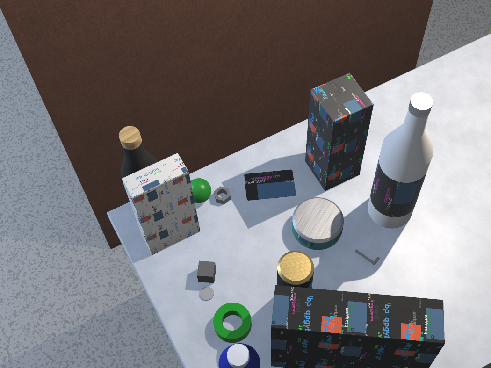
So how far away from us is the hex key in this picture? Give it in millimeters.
~1156 mm.
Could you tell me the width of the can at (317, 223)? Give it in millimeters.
~83 mm.
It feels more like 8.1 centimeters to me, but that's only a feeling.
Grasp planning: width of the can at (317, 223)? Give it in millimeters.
~83 mm.
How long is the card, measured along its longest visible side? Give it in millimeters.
~84 mm.
